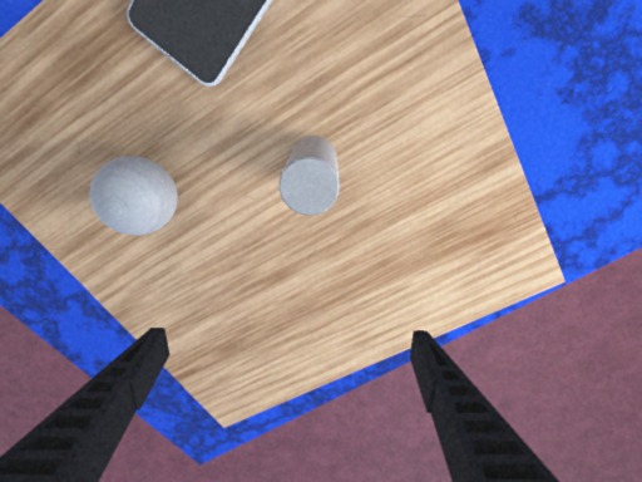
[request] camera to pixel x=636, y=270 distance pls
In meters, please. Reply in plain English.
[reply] Roughly 1.01 metres from the viewpoint.
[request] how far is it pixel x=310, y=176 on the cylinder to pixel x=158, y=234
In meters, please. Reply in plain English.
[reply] roughly 0.17 metres
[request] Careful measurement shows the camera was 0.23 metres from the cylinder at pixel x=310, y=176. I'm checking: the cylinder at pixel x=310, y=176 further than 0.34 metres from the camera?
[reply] No
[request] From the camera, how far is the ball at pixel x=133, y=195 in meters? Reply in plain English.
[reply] That's 0.26 metres.
